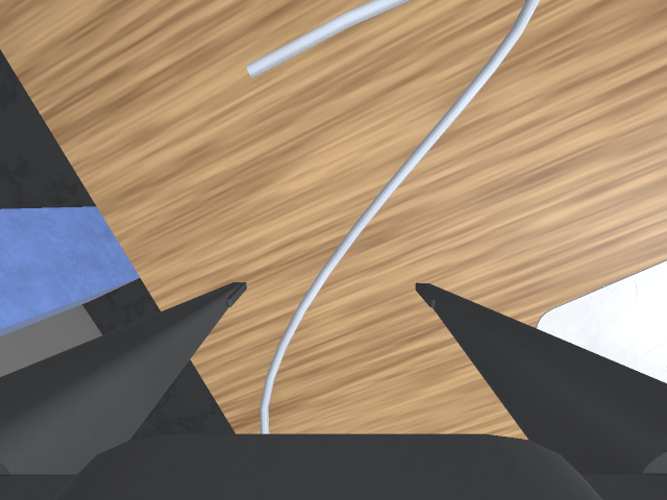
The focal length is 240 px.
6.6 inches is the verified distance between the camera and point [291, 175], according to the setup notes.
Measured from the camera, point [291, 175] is 6.6 inches away.
